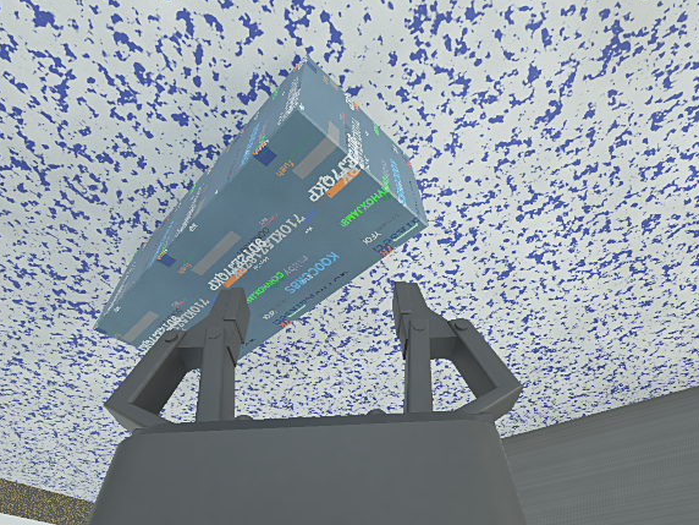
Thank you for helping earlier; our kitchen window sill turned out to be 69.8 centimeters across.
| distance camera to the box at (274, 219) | 17.5 centimeters |
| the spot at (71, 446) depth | 49 centimeters |
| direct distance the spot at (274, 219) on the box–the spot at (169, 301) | 8.3 centimeters |
